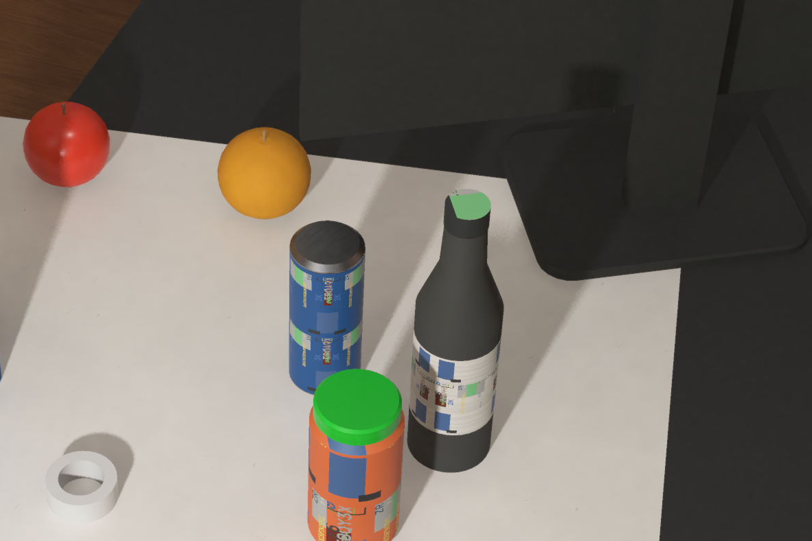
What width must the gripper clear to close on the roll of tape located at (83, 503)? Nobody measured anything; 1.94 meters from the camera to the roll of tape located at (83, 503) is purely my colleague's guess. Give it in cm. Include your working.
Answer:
Distance ≈ 155.7 cm
Edges: (46, 487), (117, 487)
Apparent span = 117 - 46 = 71 px
Focal length ≈ 2250 px
True span = distance * apparent span / focal length = 155.7 * 71 / 2250 = 4.9 cm
